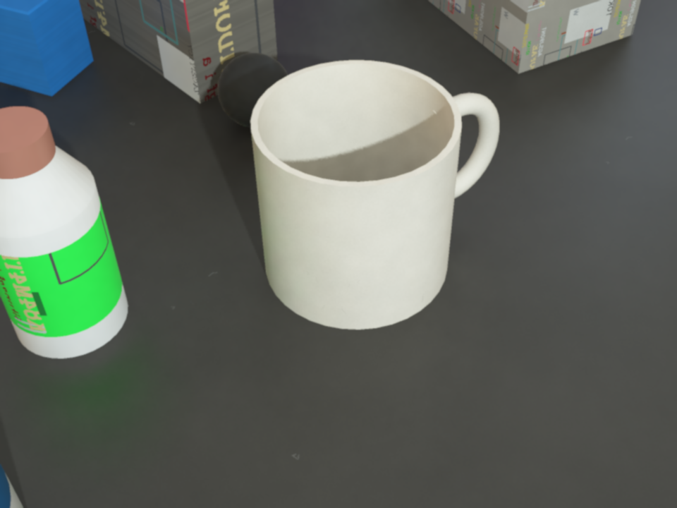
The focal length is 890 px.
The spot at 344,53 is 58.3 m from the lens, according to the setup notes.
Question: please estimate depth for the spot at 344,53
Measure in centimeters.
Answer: Roughly 58.3 cm. The 58.3 m figure must have the wrong number or unit.

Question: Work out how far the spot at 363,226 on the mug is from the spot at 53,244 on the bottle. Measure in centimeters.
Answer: 12.6 cm

